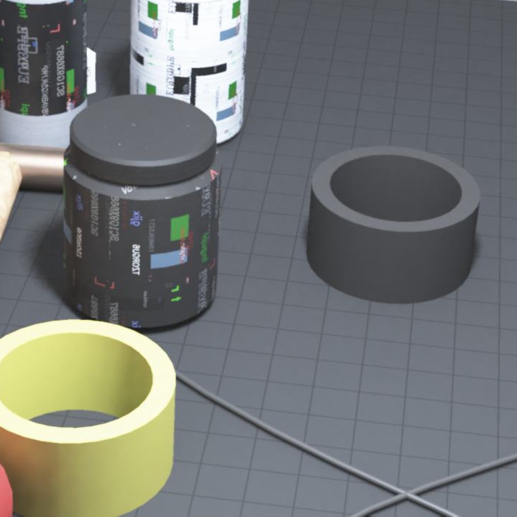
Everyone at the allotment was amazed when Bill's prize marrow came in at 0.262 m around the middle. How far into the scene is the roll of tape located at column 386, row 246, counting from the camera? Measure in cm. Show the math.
True size ≈ 9.5 cm
Opposite edges: (308, 216), (475, 233)
Apparent size = √((475 - 308)² + (233 - 216)²) = 168 px
Focal length ≈ 1740 px
Depth = focal length · true size / apparent size = 1740 · 9.5 / 168 = 98.4 cm
